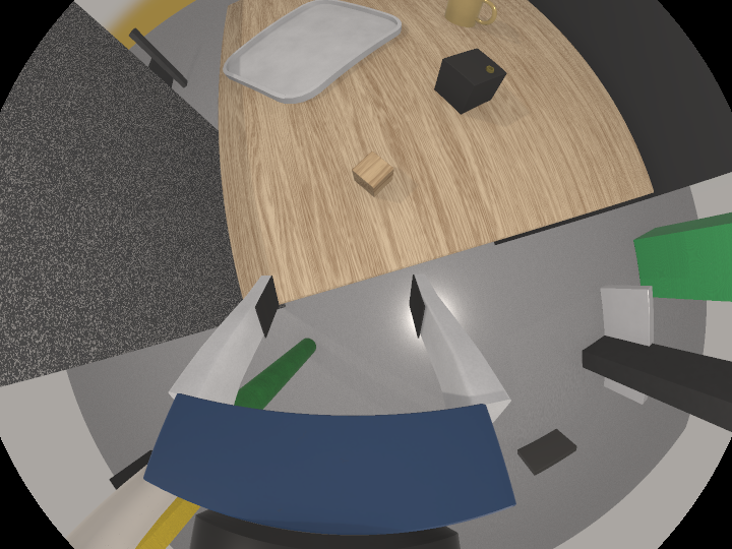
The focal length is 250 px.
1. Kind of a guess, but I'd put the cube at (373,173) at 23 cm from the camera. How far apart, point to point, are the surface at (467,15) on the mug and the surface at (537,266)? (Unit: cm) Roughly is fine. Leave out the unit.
130
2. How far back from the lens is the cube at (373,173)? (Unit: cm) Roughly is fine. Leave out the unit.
25
